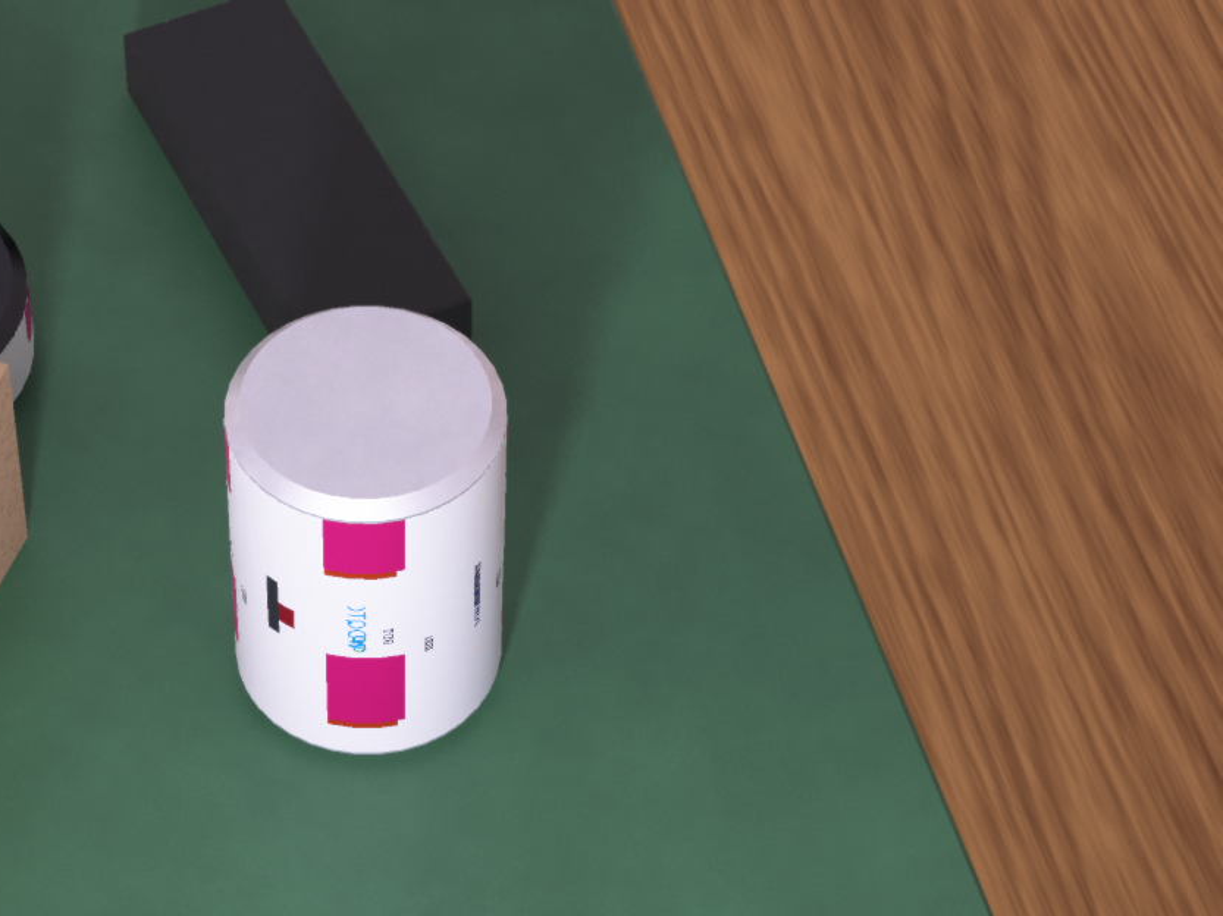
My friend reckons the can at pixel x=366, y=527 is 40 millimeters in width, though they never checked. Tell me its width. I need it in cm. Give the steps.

Distance from the camera: about 115.4 cm
Edge pixels: (229, 529), (504, 529)
Size in the image = 504 - 229 = 275 px
Focal length: about 4360 px
Real size = distance from the camera * size in the image / focal length = 115.4 * 275 / 4360 = 7.3 cm
